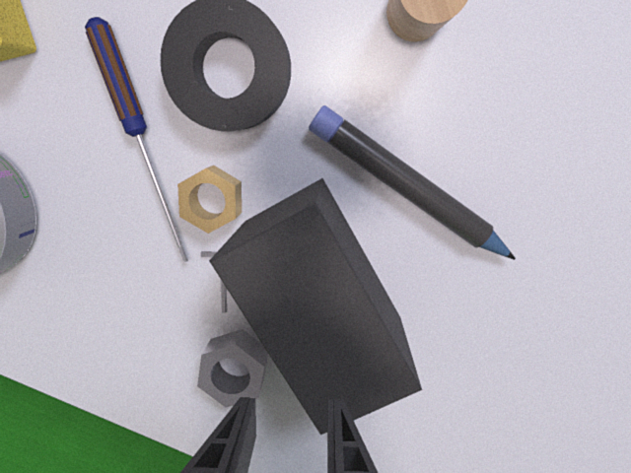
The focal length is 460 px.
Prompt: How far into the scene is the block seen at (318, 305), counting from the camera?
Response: 0.2 m

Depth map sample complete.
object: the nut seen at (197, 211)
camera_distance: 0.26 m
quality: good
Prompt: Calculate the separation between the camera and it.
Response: 0.26 m

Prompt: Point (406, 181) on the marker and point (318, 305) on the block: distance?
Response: 0.09 m

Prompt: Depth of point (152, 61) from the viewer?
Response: 0.25 m

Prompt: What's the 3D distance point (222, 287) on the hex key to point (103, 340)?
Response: 0.09 m

